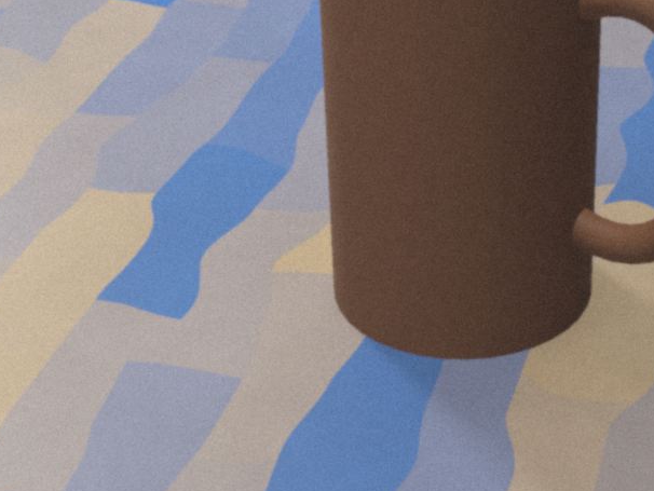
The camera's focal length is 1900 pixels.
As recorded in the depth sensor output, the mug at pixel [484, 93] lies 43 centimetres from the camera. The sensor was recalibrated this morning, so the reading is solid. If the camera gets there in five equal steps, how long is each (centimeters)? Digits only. 8.6
